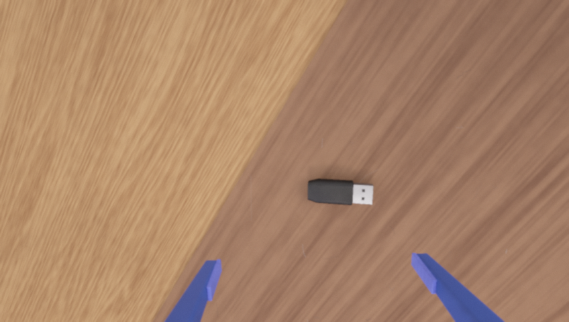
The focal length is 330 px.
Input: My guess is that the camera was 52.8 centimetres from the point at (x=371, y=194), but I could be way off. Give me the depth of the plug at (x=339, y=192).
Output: The plug at (x=339, y=192) is at a depth of 19.9 centimetres.
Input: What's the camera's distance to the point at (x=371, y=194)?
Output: Along the camera's viewing axis, the point at (x=371, y=194) is 19.8 centimetres out.
